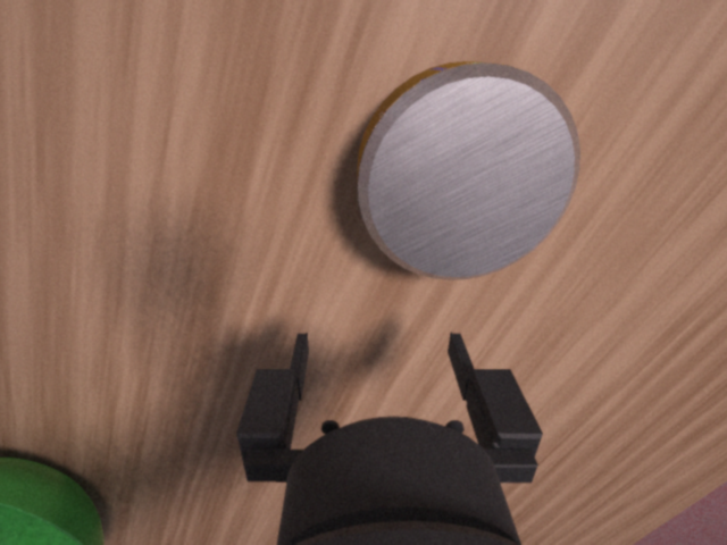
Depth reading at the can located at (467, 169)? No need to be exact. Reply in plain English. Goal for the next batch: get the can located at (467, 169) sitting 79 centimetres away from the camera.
Along the camera's viewing axis, the can located at (467, 169) is 14 centimetres out.
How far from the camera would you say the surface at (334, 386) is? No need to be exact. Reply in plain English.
Along the camera's viewing axis, the surface at (334, 386) is 25 centimetres out.
